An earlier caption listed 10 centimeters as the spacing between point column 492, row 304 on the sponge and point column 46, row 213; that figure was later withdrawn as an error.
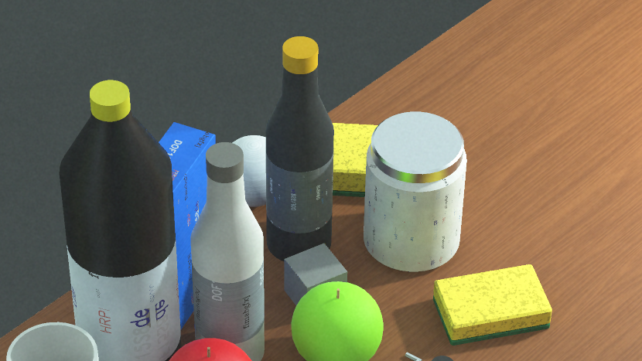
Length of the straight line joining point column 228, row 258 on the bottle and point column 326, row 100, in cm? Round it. 159 centimeters
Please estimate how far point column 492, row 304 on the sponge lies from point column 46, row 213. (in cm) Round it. Roughly 138 centimeters in a straight line.
